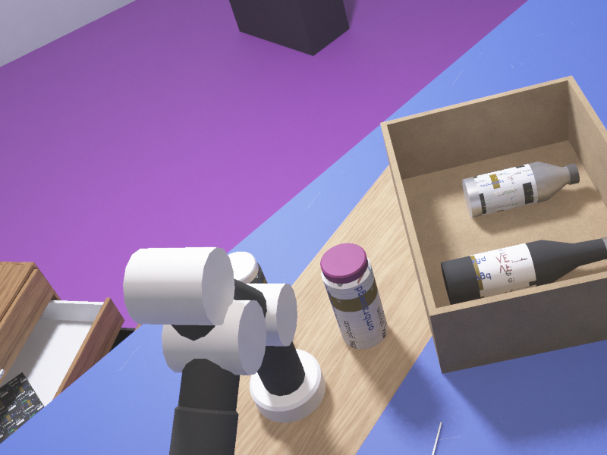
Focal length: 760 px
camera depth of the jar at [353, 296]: 95.2 cm
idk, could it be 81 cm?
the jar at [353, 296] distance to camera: 95.2 cm
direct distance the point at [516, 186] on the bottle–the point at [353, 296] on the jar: 32.8 cm
